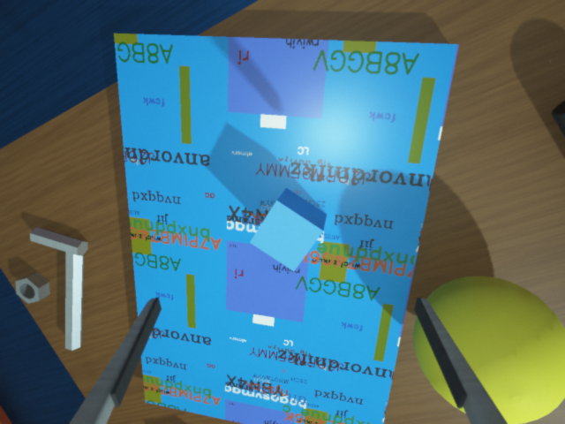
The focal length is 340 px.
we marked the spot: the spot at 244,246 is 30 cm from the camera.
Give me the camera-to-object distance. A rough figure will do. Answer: 30 cm from the camera.
